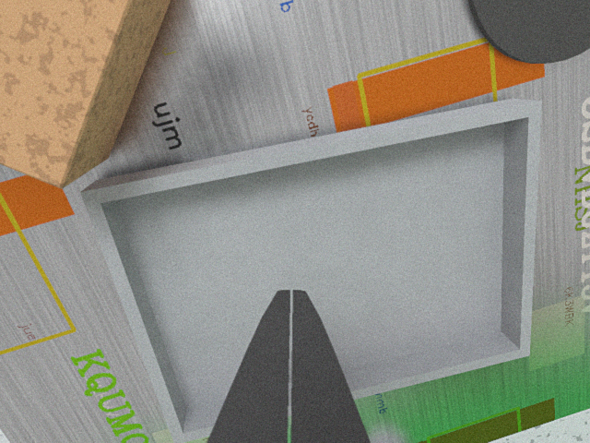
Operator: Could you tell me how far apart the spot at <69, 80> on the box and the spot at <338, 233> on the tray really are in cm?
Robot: about 13.8 cm
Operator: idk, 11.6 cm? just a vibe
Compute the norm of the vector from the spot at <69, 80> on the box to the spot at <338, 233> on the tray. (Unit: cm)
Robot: about 13.8 cm
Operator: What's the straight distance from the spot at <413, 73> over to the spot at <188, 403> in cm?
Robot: about 21.9 cm
